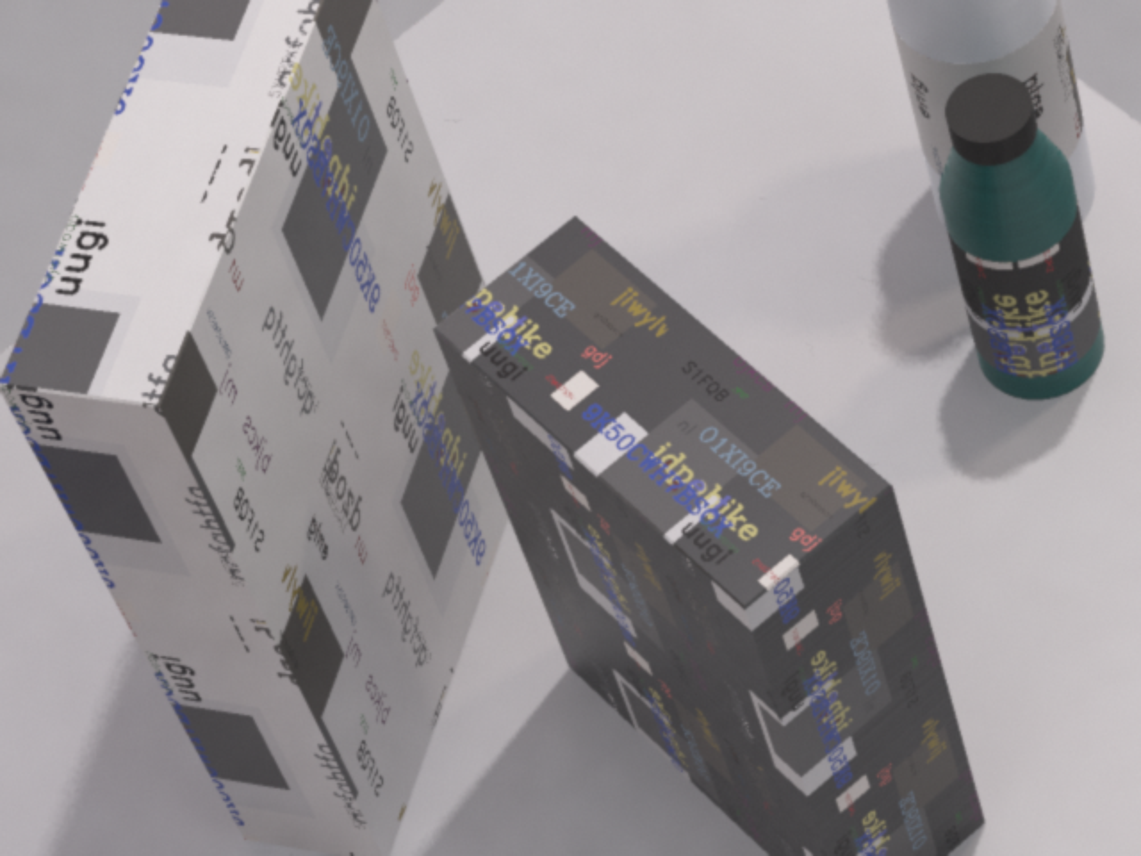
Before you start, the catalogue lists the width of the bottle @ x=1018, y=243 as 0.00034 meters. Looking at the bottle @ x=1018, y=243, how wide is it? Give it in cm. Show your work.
0.00034 meters can't be right, so I'll go by the picture.
Distance: about 158.1 cm
Edge pixels: (953, 250), (1080, 221)
Apparent span = sqrt((1080 - 953)^2 + (250 - 221)^2) = 130 px
Focal length: about 4530 px
Physical span = distance * apparent span / focal length = 158.1 * 130 / 4530 = 4.5 cm
